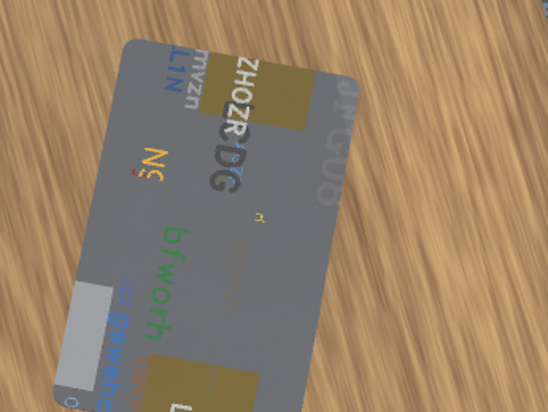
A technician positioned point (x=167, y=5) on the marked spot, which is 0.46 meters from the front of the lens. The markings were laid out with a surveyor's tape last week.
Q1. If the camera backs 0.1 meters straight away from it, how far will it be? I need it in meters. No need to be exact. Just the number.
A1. 0.56

